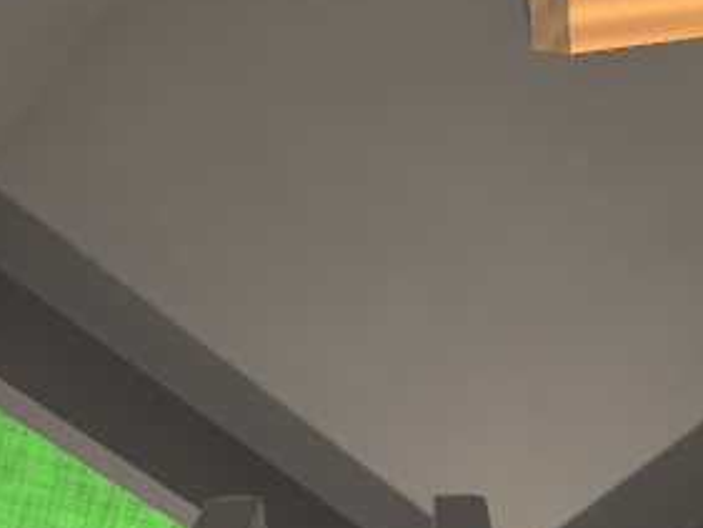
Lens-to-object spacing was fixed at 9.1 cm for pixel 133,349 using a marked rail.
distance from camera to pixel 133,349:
9.1 cm
